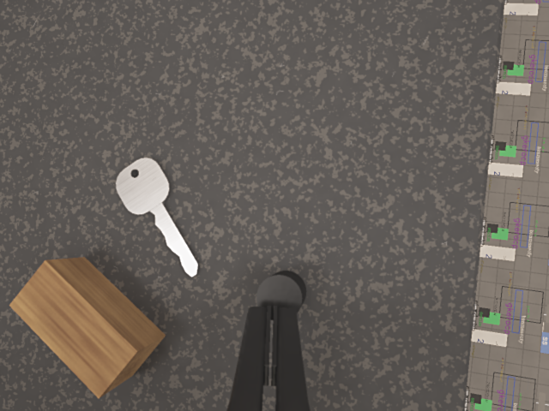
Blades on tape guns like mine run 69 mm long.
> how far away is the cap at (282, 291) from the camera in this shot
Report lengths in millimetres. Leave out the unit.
145
